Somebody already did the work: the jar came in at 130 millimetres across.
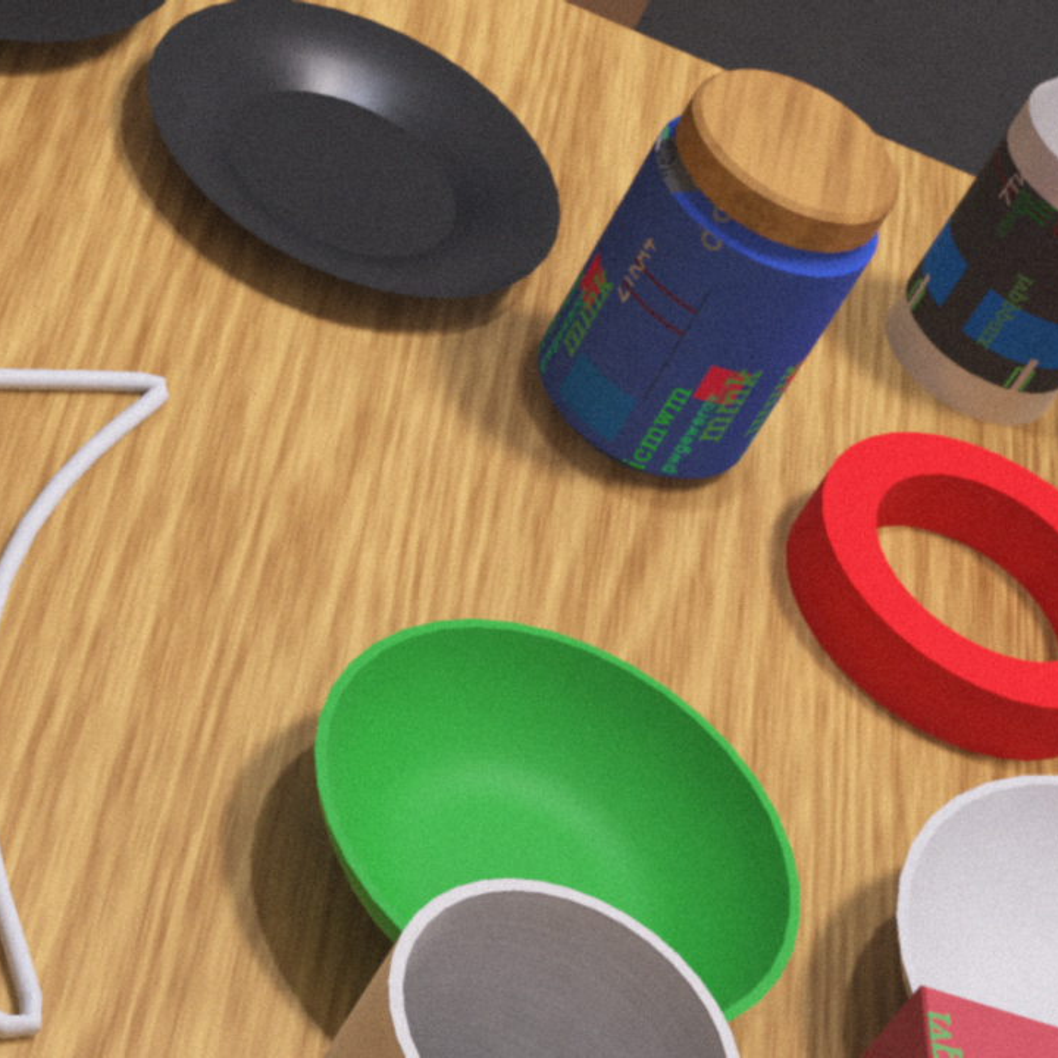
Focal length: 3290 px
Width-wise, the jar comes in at 130 millimetres.
